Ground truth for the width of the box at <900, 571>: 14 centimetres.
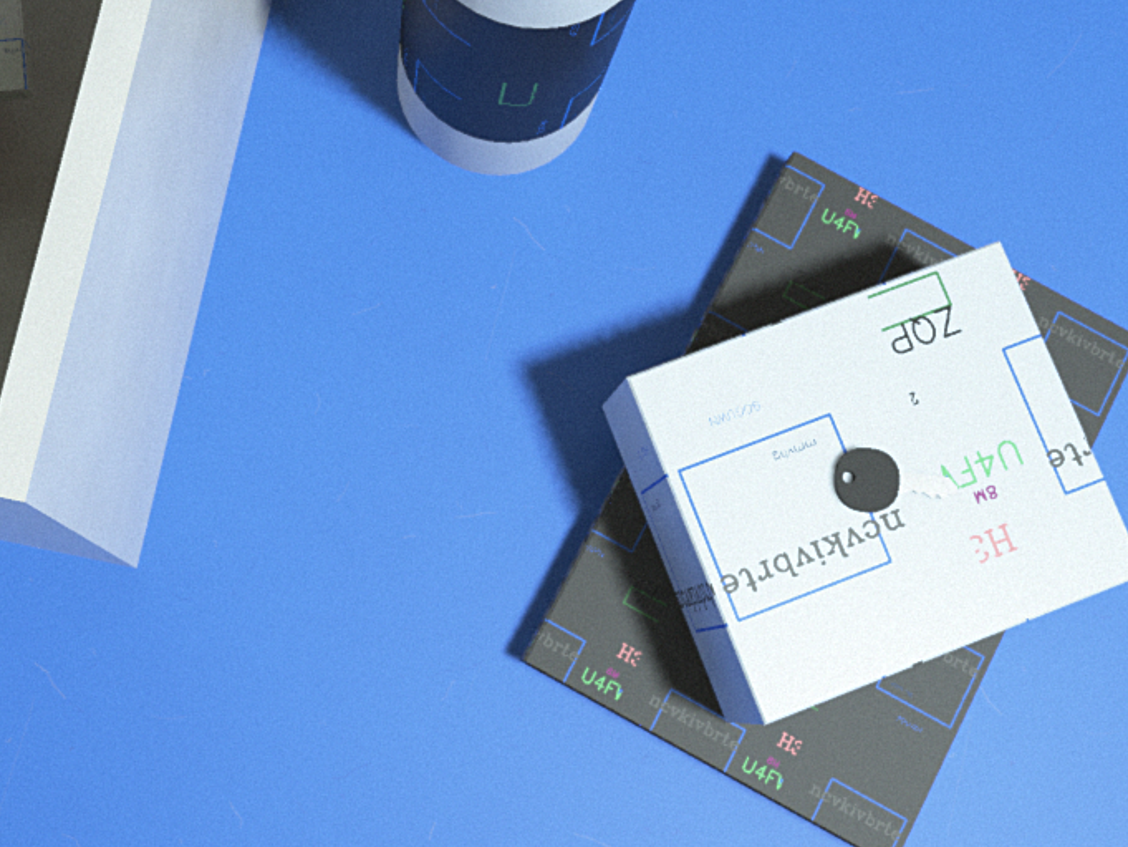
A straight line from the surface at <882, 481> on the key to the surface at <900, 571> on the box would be 2.8 centimetres long.
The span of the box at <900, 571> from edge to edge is 14 centimetres.
